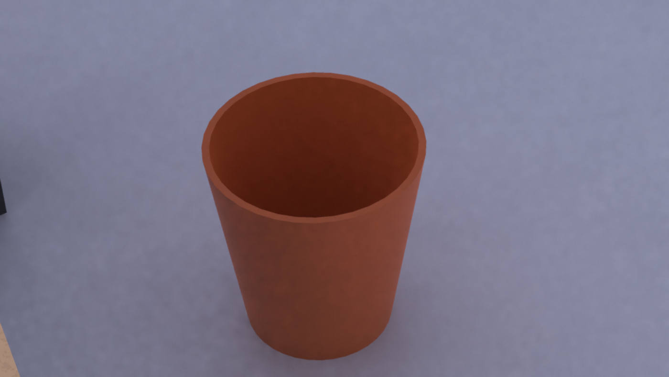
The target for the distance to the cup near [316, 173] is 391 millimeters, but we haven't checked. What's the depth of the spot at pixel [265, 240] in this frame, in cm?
70 cm
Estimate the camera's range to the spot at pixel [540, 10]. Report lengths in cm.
92.5 cm
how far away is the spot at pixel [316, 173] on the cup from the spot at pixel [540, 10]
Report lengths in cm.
20.6 cm
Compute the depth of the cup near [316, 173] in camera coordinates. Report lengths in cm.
77.4 cm
